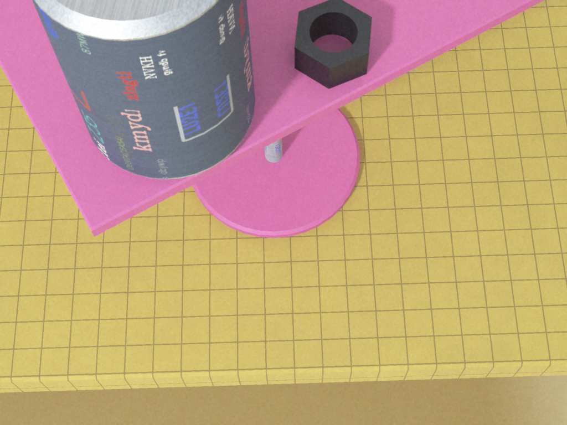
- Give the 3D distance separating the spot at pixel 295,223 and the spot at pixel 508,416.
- around 68.2 cm
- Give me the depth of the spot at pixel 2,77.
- around 65.5 cm
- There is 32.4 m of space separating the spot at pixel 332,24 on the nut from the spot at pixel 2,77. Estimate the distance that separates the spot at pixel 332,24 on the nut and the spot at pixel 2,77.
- Roughly 32.4 cm. The 32.4 m figure must have the wrong number or unit.
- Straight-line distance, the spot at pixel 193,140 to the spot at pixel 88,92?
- around 4.7 cm
